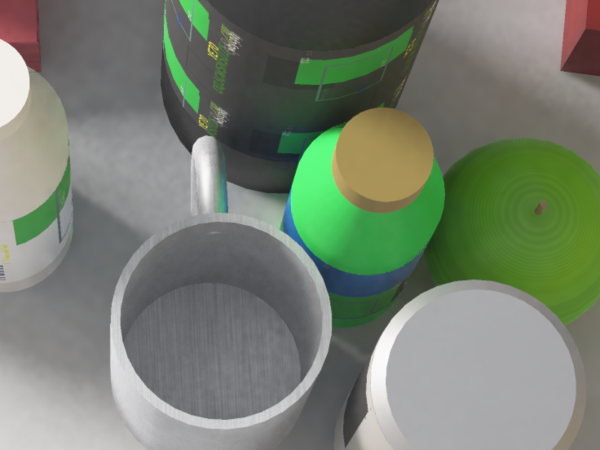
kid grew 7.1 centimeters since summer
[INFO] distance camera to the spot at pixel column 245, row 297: 79.2 centimeters
